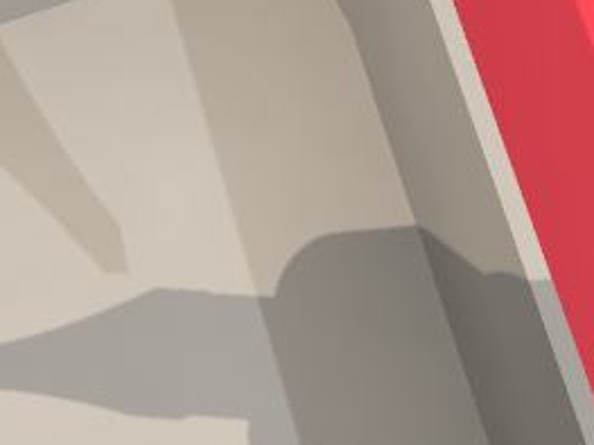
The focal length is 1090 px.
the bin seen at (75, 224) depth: 19.8 centimeters
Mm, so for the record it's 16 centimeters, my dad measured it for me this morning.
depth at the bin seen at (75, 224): 16 centimeters
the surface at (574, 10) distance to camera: 17.2 centimeters
